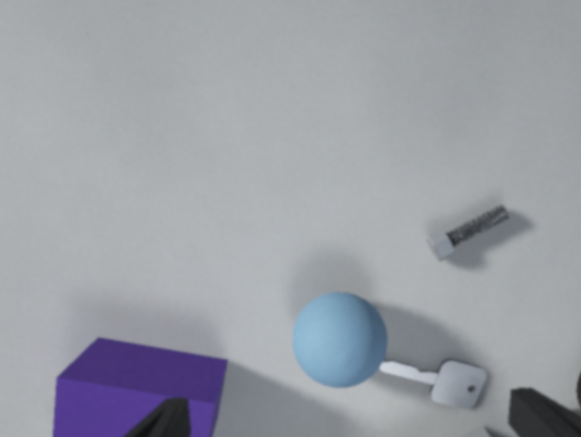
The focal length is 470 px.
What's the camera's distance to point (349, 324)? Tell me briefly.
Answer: 18.6 centimeters.
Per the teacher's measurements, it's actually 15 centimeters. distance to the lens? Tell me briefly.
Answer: 15 centimeters.
